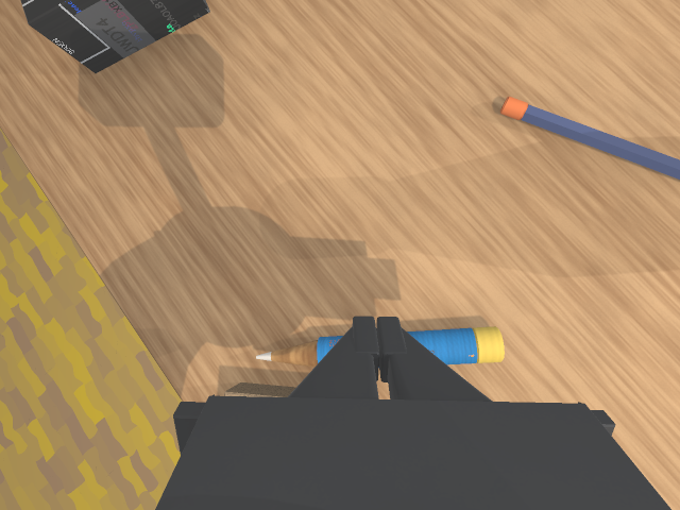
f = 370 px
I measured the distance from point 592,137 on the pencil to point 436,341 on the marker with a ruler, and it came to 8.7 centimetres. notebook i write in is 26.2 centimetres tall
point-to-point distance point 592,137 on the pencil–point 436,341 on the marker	8.7 centimetres
